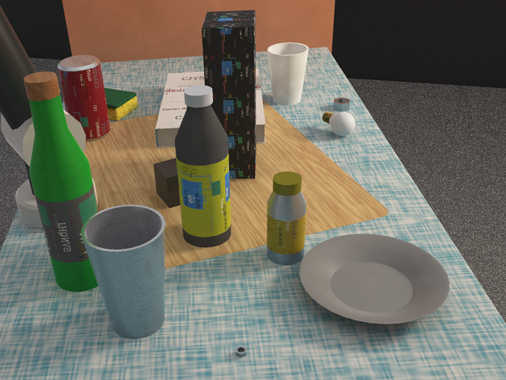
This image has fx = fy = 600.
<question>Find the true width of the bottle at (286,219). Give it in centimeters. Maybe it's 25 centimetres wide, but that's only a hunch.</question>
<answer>4.1</answer>
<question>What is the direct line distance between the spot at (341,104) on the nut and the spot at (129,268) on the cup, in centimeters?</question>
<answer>61</answer>
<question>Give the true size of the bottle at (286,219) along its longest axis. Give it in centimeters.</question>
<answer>10.5</answer>
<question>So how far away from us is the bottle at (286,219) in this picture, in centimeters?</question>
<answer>64.2</answer>
